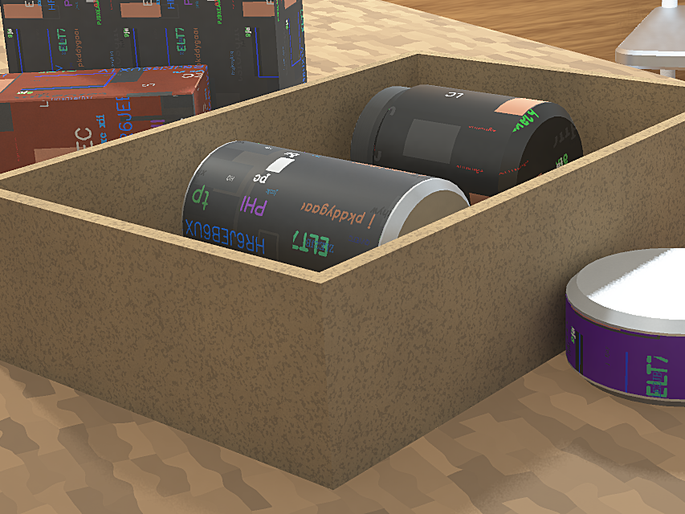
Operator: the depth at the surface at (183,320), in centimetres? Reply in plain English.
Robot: The depth is 51.3 cm.
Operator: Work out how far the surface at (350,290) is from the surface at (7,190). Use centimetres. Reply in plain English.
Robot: The distance is about 17.7 cm.
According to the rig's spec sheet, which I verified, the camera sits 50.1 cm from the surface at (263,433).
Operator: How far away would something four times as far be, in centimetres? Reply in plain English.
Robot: It works out to 200.4 cm.
